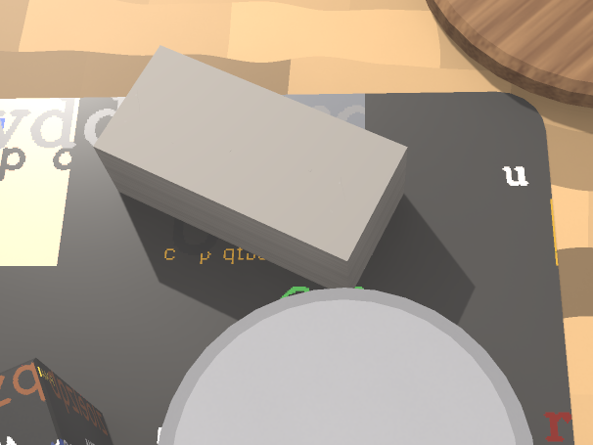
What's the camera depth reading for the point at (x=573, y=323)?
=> 300 mm.
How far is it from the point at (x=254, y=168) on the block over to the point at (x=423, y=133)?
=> 70 mm.
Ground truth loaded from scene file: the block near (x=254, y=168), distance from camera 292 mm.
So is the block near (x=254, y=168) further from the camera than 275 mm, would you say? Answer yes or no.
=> Yes.
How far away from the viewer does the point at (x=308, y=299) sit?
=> 194 mm.
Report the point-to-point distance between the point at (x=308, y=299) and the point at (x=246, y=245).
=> 121 mm.
